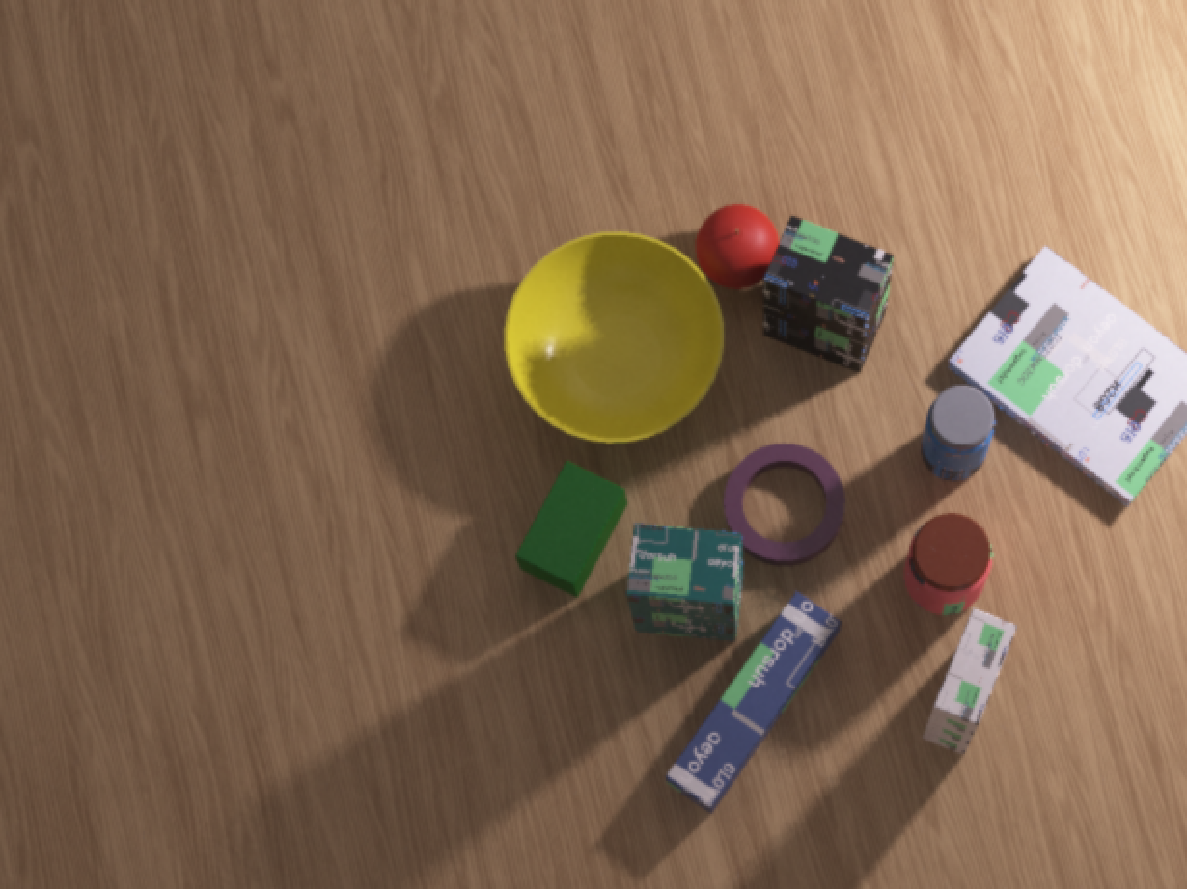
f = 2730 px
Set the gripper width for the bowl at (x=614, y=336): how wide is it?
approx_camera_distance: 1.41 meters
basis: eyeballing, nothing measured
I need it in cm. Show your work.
Distance: about 246.8 cm
Edge pixels: (538, 261), (689, 411)
Apparent span = sqrt((689 - 538)^2 + (411 - 261)^2) = 213 px
Actual span = distance * apparent span / focal length = 246.8 * 213 / 2730 = 19.3 cm
